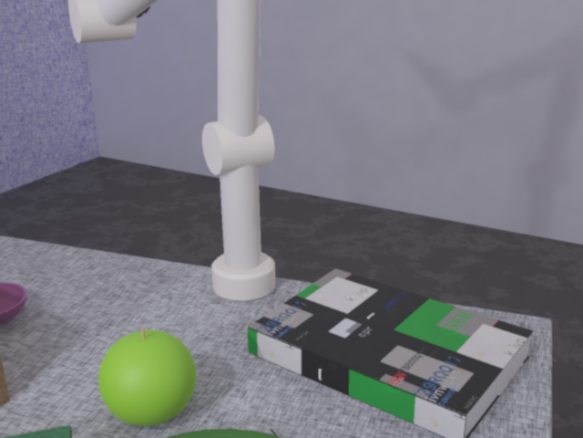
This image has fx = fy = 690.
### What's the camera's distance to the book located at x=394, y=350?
64.9 centimeters

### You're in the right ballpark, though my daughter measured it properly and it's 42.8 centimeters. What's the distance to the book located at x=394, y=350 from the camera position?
42.8 centimeters

